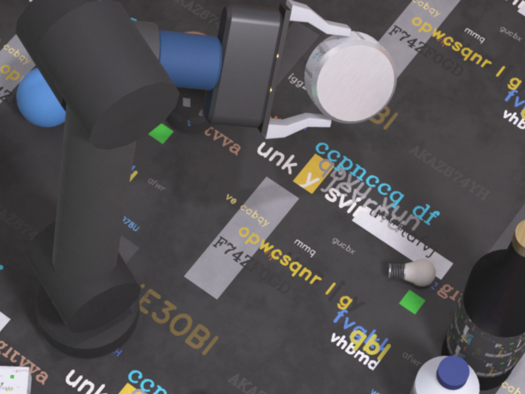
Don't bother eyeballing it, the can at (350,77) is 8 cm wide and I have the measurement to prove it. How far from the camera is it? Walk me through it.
Actual size ~ 8.0 cm (your figure)
Edges: (316, 105), (384, 48)
Size in the image = sqrt((384 - 316)**2 + (105 - 48)**2) = 89 px
Focal length ~ 1650 px
Depth = focal length * actual size / size in the image = 1650 * 8.0 / 89 = 148.3 cm
